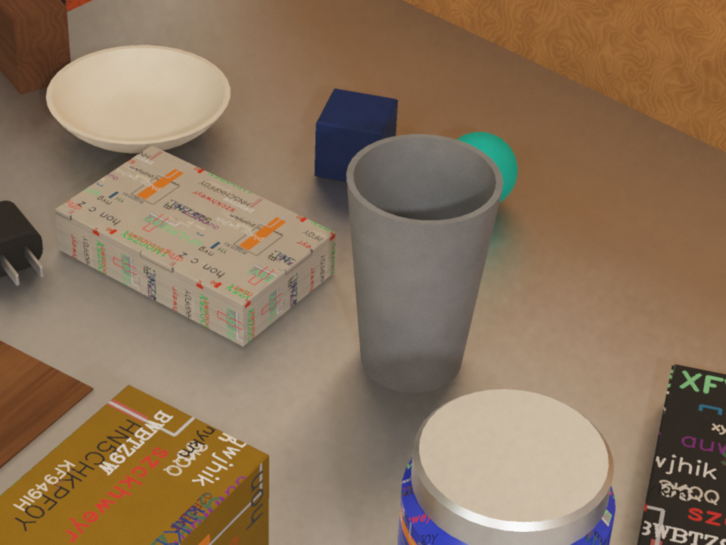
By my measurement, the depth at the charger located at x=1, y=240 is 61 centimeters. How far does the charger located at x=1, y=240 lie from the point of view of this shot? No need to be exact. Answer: 61 centimeters
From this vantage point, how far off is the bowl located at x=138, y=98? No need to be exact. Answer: 71 centimeters
